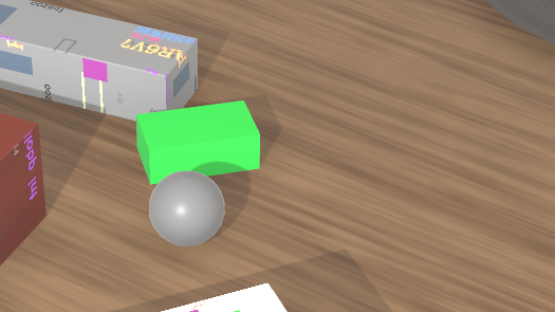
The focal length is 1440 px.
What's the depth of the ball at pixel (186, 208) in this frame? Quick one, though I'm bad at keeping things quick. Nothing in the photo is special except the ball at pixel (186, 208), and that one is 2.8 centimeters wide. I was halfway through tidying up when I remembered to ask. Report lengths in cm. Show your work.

Physical span ≈ 2.8 cm (as stated)
Edge pixels: (149, 208), (224, 208)
Span in pixels = 224 - 149 = 75 px
Distance from the camera = focal length * physical span / span in pixels = 1440 * 2.8 / 75 = 53.8 cm
